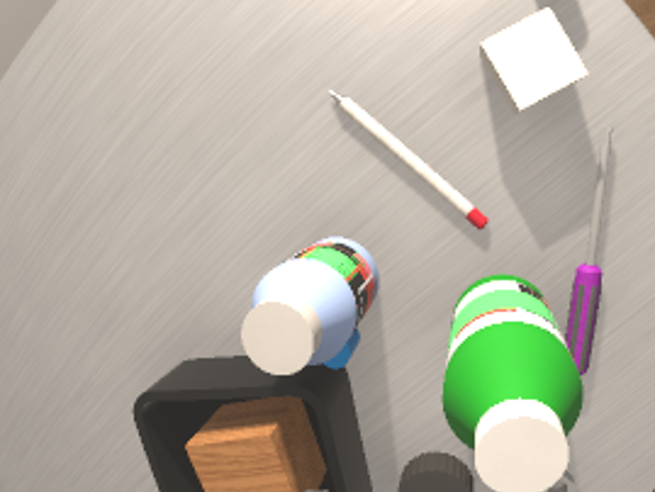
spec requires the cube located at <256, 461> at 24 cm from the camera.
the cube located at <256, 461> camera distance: 28.4 cm.
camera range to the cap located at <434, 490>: 30.1 cm.
